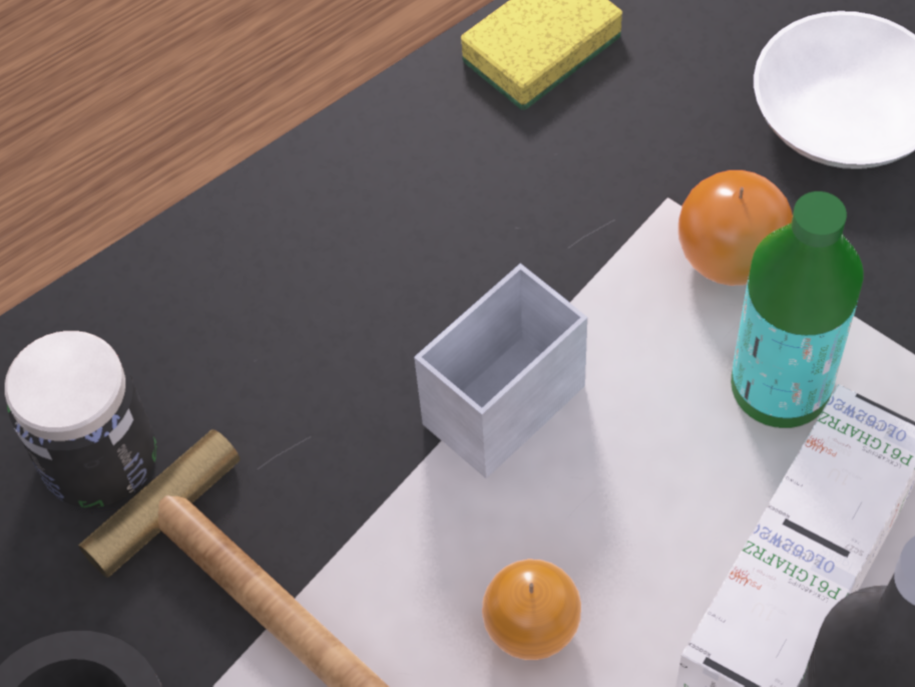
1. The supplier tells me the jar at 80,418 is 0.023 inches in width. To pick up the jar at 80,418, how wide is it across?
Roughly 2.9 inches. The 0.023 inches figure must have the wrong number or unit.
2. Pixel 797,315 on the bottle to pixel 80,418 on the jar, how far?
16.9 inches
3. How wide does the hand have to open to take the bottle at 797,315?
2.6 inches
